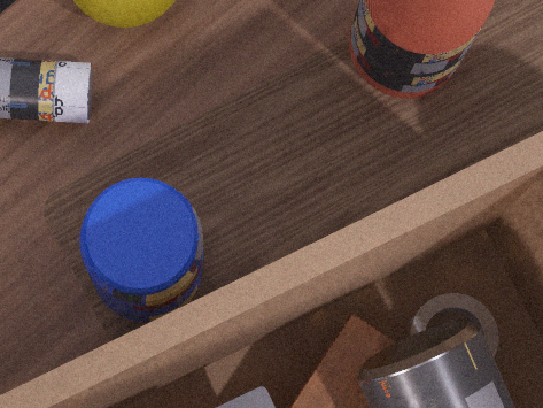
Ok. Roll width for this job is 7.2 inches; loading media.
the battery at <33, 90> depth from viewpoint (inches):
39
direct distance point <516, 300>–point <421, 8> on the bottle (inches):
7.8
